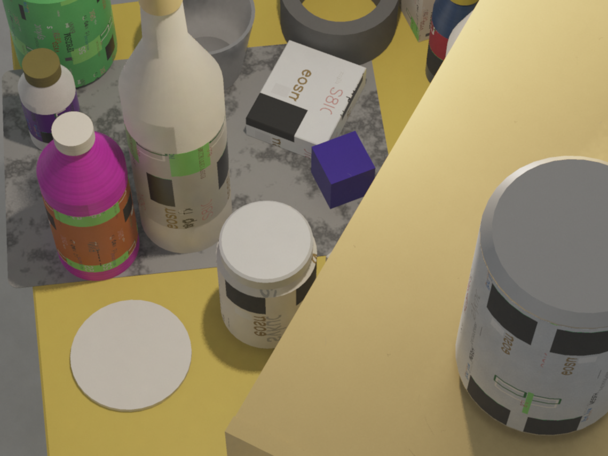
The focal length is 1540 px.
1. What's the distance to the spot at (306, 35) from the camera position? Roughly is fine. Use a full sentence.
The camera sees the spot at (306, 35) at a depth of 133 centimetres.
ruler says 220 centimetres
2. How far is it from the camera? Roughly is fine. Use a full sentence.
The spot at (306, 35) has a depth from the camera of 220 centimetres.
